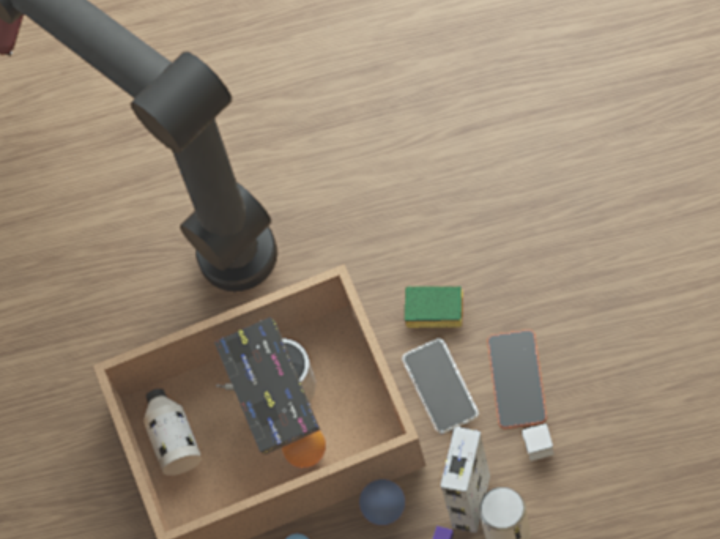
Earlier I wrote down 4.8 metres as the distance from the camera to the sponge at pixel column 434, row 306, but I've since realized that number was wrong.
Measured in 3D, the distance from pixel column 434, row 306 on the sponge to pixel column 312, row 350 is 0.2 metres.
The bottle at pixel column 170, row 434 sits 3.83 metres from the camera.
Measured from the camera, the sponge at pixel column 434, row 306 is 3.9 metres away.
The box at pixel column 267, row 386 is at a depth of 3.77 metres.
